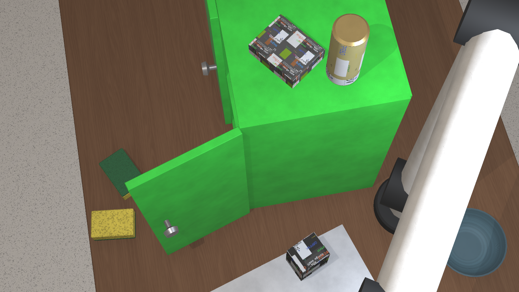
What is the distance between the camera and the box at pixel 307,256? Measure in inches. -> 55
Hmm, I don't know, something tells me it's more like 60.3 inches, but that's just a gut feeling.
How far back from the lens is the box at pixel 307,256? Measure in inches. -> 55
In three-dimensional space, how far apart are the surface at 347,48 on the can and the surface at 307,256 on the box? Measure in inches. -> 20.5
